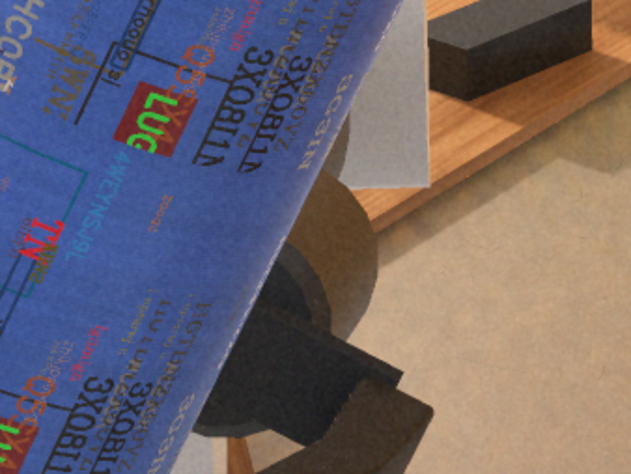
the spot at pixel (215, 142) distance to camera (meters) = 0.723
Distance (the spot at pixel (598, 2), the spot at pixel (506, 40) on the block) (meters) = 0.082
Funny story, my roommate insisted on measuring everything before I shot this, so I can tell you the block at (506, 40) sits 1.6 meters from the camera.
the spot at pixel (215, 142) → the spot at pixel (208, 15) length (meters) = 0.021
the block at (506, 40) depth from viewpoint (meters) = 1.6
